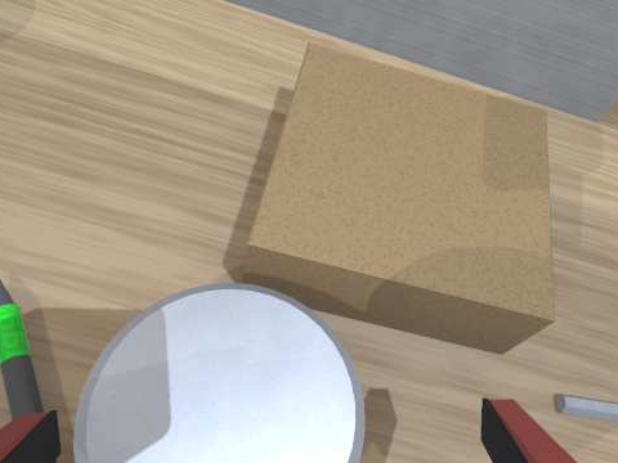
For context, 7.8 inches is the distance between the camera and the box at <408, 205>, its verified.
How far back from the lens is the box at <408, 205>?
7.8 inches
